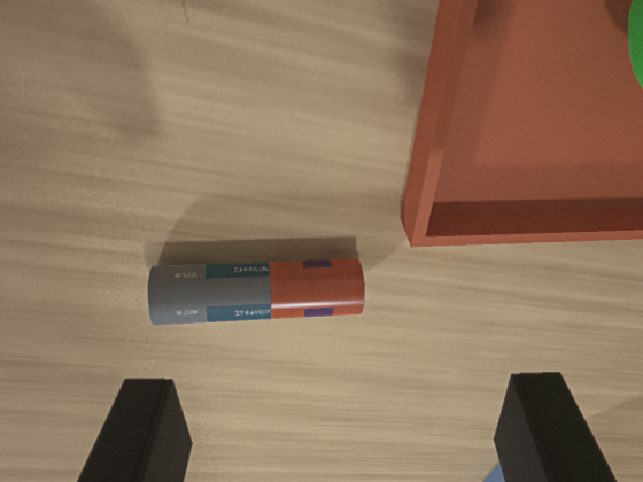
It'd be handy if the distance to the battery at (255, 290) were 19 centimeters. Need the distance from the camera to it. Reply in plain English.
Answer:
It's about 16.1 centimeters away.
